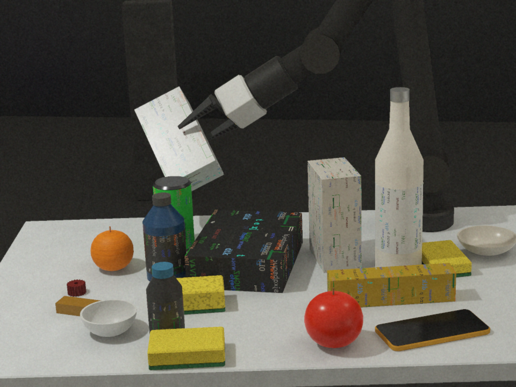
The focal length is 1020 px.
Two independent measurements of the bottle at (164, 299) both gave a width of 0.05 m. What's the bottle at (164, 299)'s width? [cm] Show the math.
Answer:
Physical size ≈ 5.0 cm (given)
So the width is 5.0 cm.
